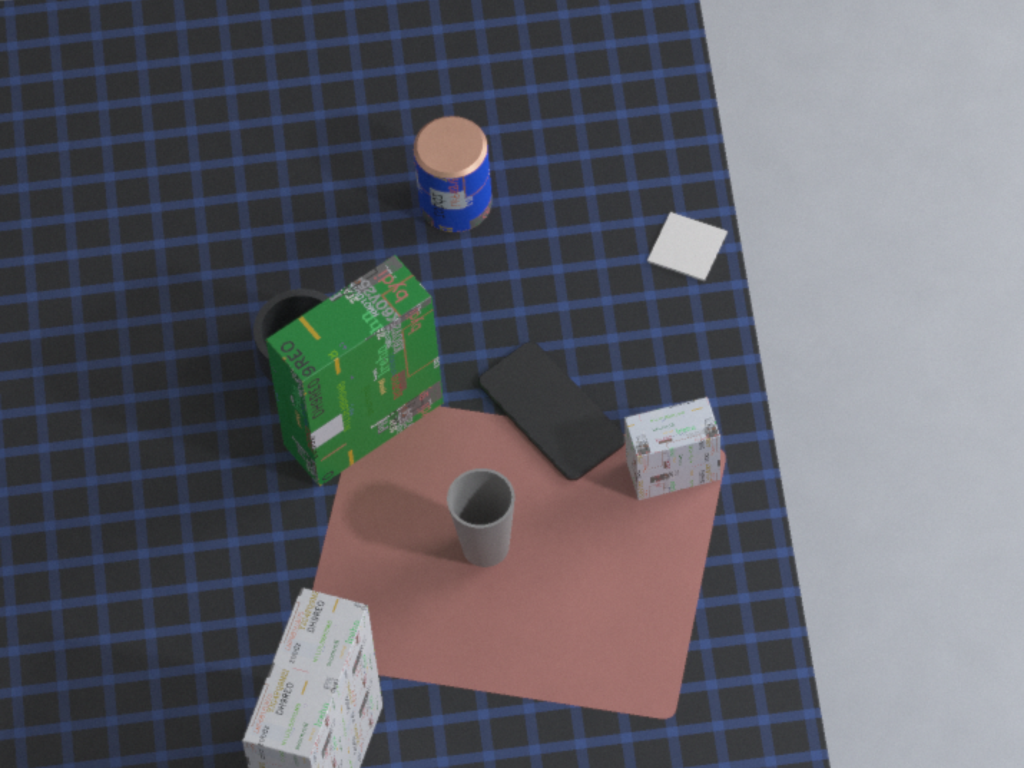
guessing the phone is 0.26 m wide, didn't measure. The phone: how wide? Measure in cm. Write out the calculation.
Depth: about 467.3 cm
Edge pixels: (526, 435), (578, 385)
Span in the image = sqrt((578 - 526)^2 + (435 - 385)^2) = 72 px
Focal length: about 4700 px
True span = depth * span in the image / focal length = 467.3 * 72 / 4700 = 7.2 cm
